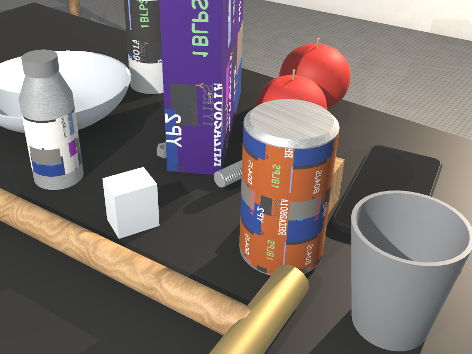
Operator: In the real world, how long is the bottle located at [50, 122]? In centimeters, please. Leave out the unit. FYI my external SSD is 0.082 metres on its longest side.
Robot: 12.9
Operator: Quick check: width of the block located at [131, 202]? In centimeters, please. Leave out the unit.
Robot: 4.6
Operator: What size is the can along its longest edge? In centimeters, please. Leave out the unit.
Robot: 12.1
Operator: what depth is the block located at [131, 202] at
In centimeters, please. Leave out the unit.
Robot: 47.5
